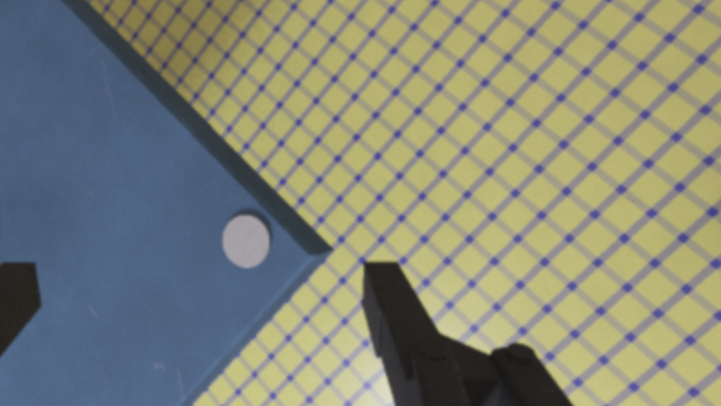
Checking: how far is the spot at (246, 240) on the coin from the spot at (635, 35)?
Approx. 888 millimeters.
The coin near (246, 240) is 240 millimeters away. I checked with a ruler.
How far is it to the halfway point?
120 millimeters.
